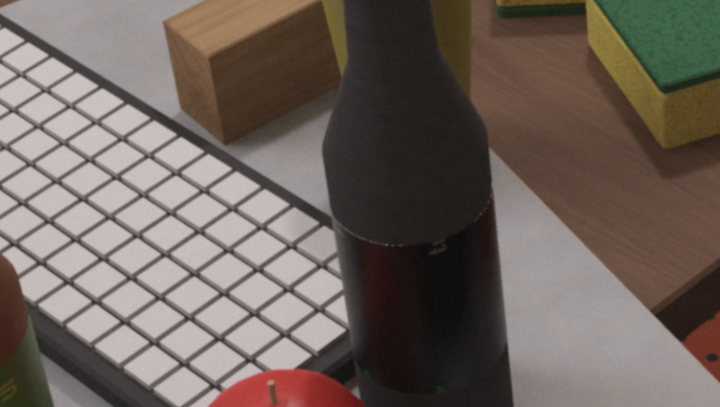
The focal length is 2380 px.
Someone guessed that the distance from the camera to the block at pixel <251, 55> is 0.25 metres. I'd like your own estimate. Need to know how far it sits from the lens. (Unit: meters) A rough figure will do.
1.07 metres
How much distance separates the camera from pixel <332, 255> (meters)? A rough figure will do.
1 metre
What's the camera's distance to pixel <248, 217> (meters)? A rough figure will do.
1.02 metres
